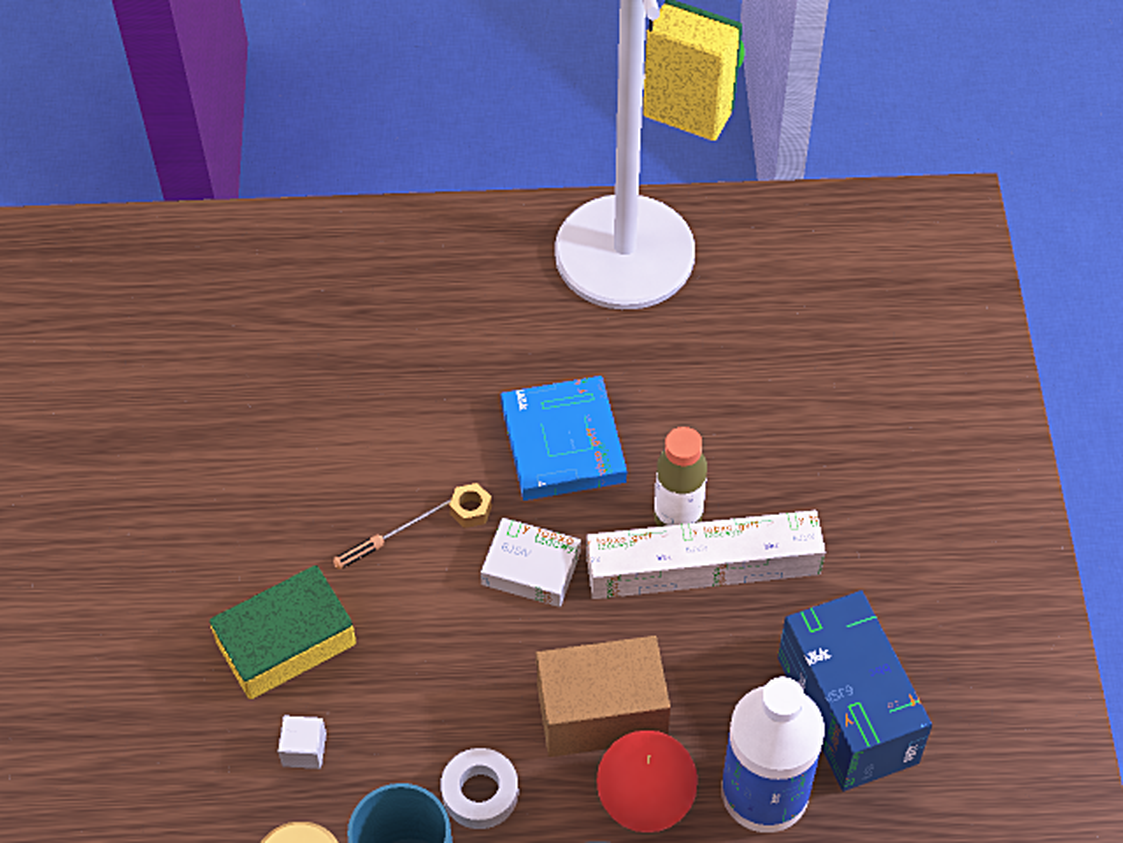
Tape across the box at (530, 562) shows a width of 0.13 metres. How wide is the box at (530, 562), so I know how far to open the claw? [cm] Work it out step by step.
Physical size: about 13.0 cm (as stated)
Answer: 13.0 cm
